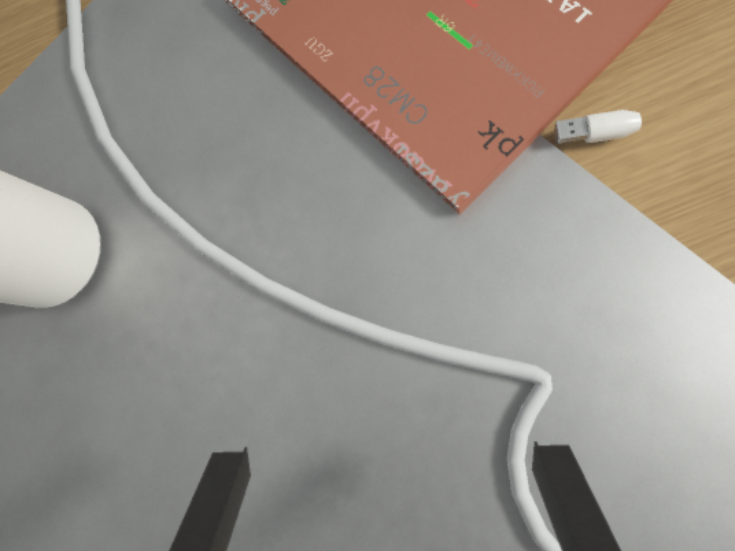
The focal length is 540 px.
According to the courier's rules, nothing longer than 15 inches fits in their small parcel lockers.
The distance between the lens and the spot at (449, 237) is 9 inches.
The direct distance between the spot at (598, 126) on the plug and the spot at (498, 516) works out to 6 inches.
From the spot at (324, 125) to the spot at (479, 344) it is 5 inches.
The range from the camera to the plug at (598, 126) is 8 inches.
